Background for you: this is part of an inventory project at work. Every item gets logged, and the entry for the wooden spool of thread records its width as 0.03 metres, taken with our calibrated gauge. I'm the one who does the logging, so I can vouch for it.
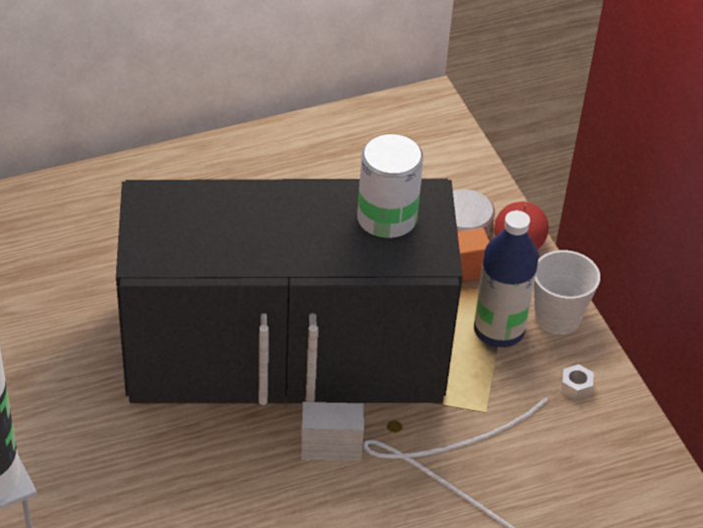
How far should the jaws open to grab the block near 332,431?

Approximately 0.08 metres.

